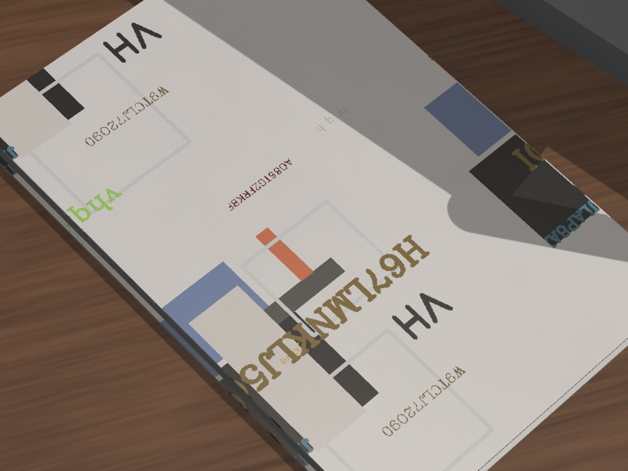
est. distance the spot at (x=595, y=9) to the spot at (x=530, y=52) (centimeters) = 2.4
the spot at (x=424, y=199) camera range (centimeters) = 59.7
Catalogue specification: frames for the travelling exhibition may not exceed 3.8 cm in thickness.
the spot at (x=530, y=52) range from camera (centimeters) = 64
